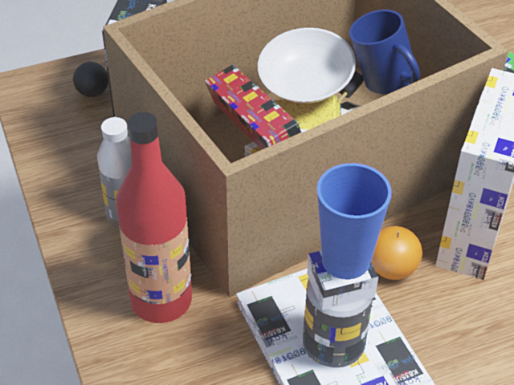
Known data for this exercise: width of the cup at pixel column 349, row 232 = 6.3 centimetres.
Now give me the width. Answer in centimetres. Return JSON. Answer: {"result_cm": 6.3}
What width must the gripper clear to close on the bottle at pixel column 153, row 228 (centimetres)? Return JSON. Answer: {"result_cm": 7.4}
